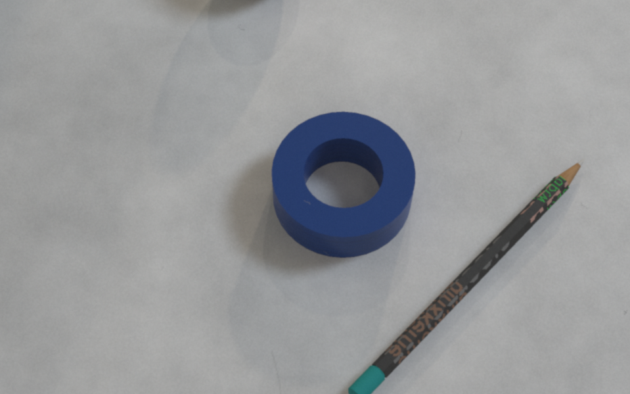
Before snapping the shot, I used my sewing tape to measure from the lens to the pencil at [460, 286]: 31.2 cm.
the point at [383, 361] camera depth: 30.1 cm
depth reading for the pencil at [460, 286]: 31.2 cm
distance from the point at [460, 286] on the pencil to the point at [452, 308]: 0.7 cm
